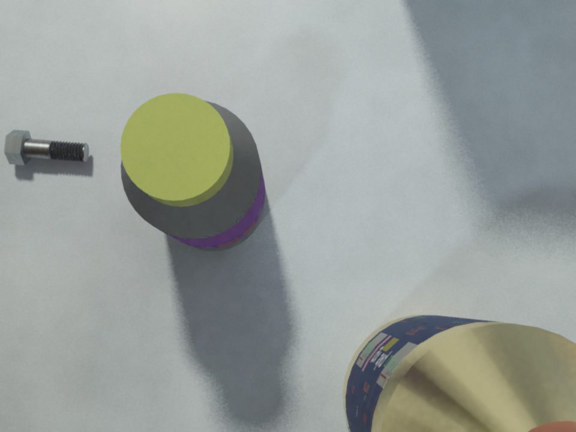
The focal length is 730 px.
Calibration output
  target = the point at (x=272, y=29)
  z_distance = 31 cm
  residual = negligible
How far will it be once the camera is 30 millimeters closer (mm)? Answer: 280 millimeters
